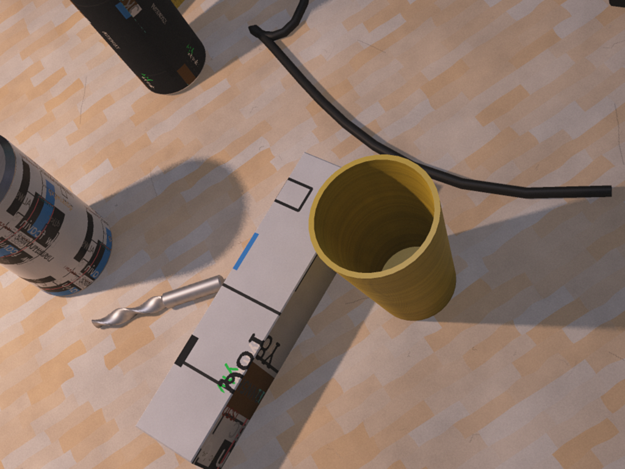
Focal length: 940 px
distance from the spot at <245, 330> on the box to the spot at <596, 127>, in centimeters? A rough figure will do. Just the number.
25
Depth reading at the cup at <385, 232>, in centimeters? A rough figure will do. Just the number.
56
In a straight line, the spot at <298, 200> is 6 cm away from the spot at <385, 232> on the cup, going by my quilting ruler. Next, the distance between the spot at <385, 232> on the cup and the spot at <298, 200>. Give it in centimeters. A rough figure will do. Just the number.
6
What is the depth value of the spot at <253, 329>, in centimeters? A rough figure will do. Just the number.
57
